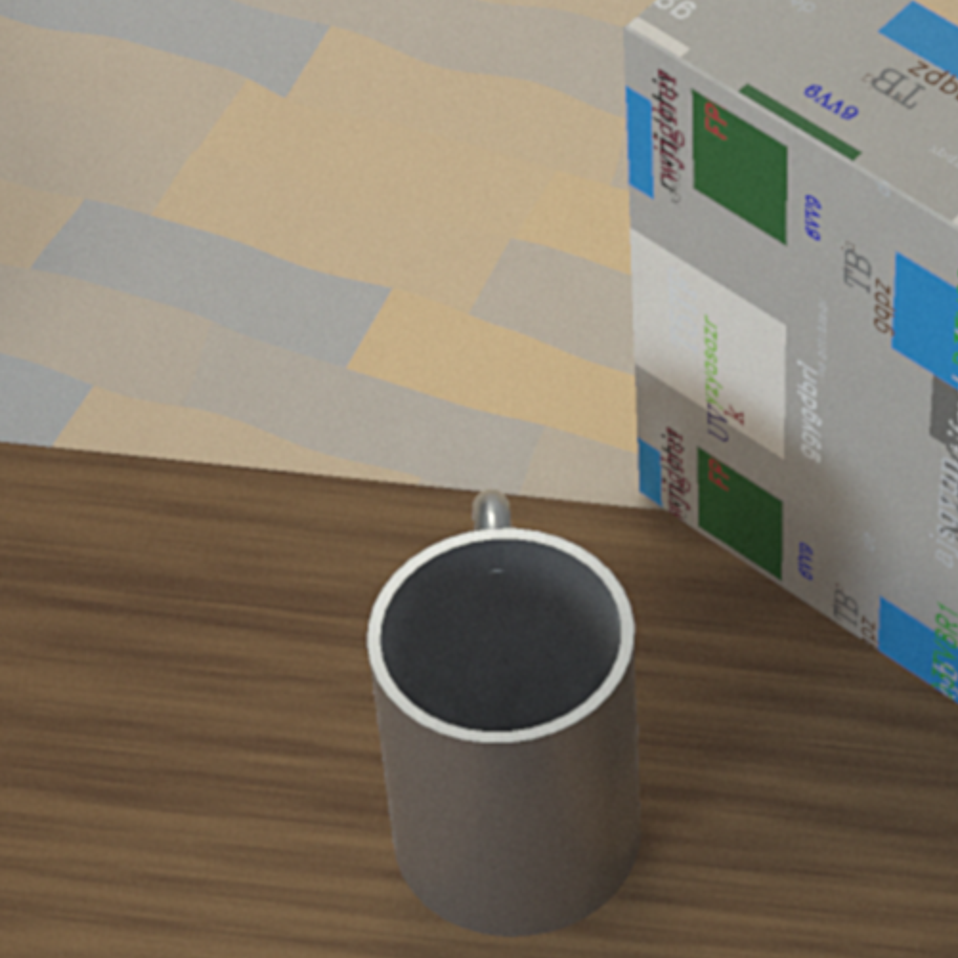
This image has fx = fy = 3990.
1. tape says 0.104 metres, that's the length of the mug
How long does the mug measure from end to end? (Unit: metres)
No need to estimate: it's 0.104 metres.
